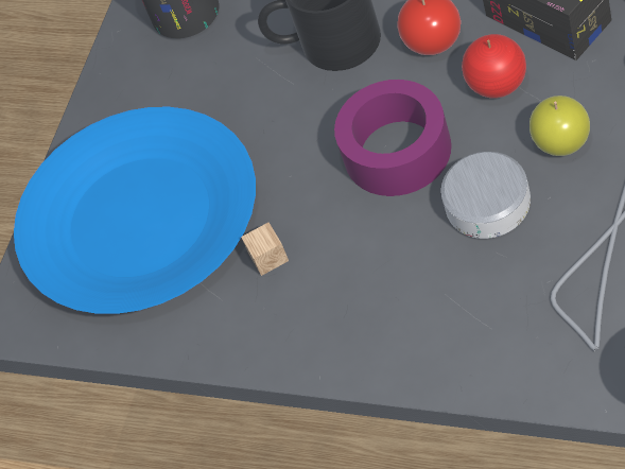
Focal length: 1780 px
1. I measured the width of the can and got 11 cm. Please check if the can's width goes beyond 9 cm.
Yes
